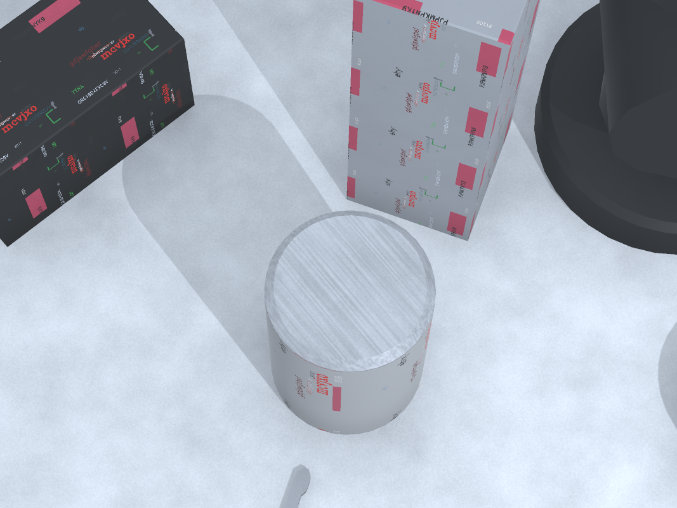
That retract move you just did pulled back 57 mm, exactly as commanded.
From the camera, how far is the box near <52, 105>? 797 mm
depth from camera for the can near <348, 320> 720 mm
